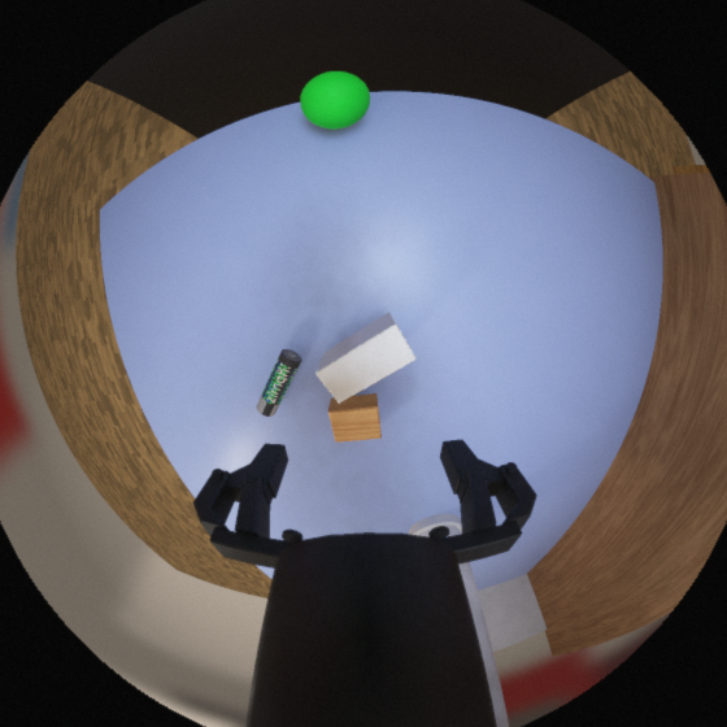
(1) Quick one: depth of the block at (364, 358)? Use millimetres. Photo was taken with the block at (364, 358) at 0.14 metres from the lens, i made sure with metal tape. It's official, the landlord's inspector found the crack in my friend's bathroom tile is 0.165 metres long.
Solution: 140 millimetres
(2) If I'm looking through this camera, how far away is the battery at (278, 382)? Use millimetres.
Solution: 170 millimetres
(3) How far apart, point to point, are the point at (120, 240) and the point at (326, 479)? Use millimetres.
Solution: 328 millimetres
